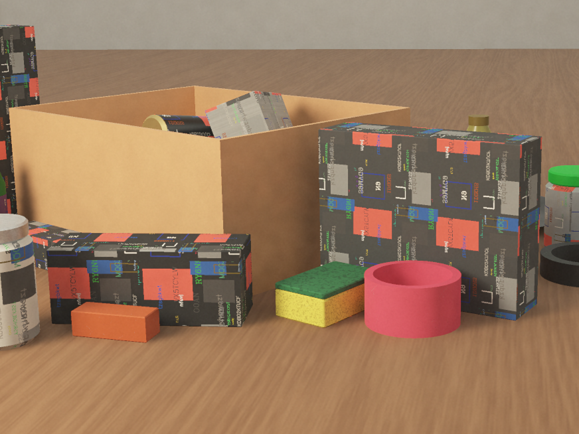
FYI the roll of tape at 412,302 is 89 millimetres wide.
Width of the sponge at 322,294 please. 91 millimetres
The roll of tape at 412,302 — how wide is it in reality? 89 millimetres
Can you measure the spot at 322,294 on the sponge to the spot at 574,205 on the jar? 371 millimetres
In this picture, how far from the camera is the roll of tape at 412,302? 945 millimetres
